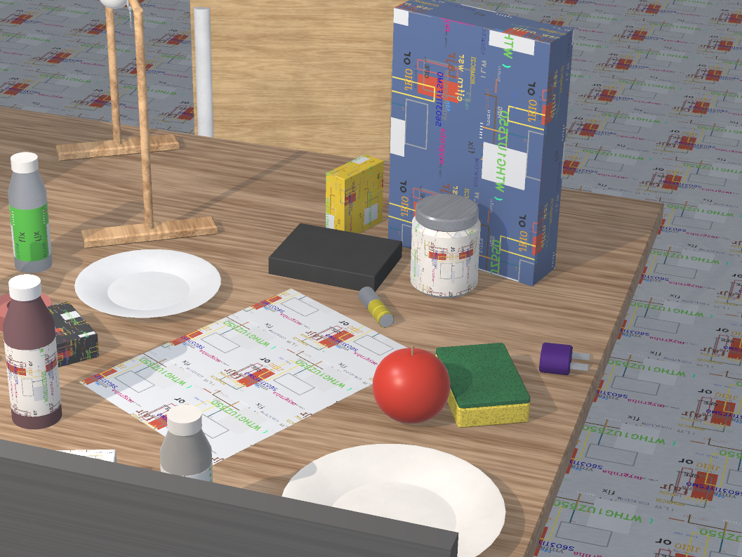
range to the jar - 1.86 meters
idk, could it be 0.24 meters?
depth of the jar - 1.86 meters
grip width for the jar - 0.08 meters
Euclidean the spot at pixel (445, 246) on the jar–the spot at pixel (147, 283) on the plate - 0.34 meters
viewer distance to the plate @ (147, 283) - 1.92 meters
